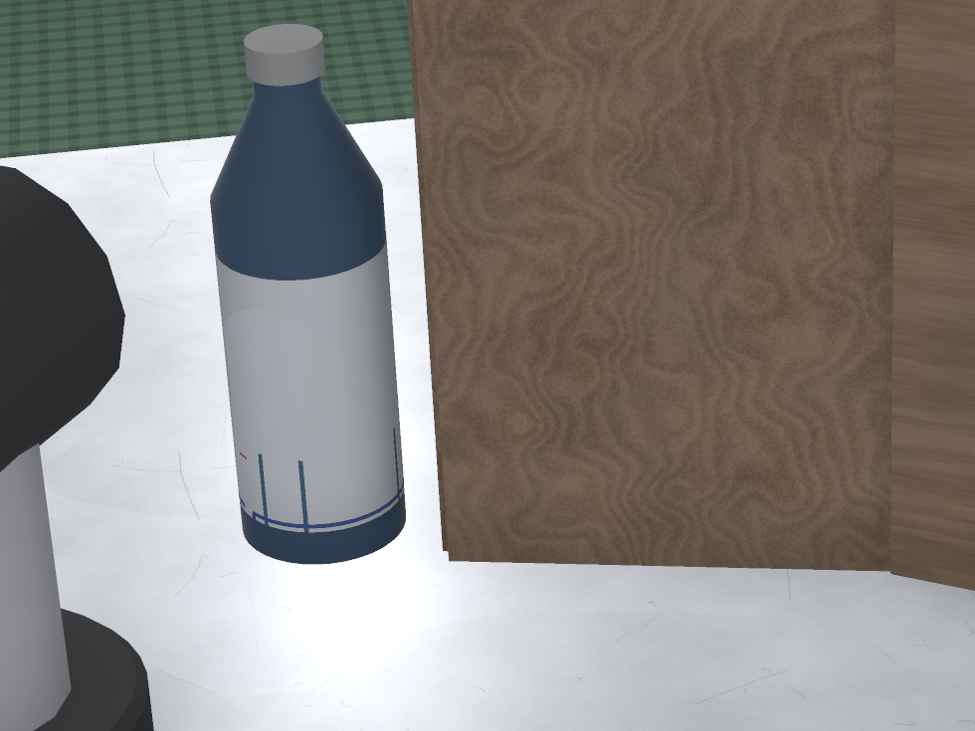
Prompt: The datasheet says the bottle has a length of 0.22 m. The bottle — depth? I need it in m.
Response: 1.22

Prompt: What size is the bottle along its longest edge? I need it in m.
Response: 0.22

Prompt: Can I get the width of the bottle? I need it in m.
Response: 0.07

